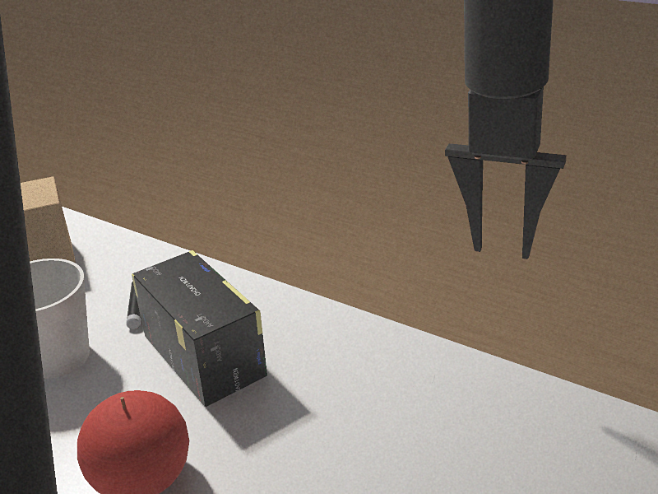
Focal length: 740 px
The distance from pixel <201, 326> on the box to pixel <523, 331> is 144 cm.
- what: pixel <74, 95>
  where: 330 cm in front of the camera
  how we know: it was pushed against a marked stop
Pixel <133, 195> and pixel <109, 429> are 208 cm apart.
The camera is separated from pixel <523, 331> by 181 cm.
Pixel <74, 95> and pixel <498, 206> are 200 cm apart.
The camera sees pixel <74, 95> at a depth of 330 cm.
